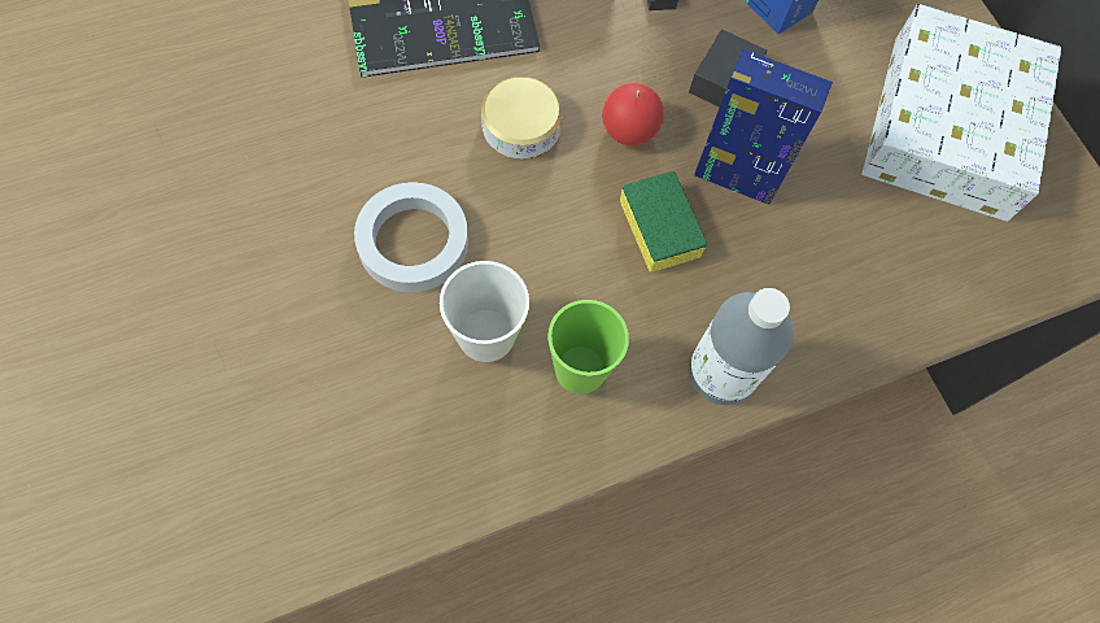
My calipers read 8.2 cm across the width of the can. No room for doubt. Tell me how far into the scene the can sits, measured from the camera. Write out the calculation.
Real size = 8.2 cm (as stated)
Edges: (481, 118), (561, 118)
Apparent size = 561 − 481 = 80 px
Focal length ≈ 890 px
Distance from the camera = focal length × real size / apparent size = 890 × 8.2 / 80 = 91.2 cm
